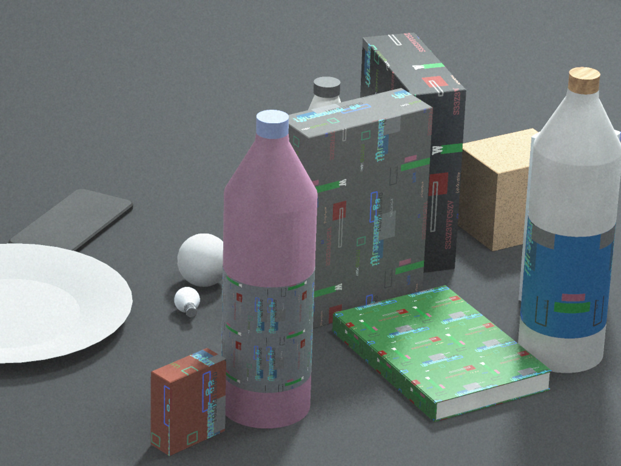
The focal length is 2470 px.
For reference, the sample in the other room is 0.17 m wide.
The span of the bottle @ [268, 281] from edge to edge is 0.09 m.
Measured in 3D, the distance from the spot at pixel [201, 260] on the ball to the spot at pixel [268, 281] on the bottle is 0.3 m.
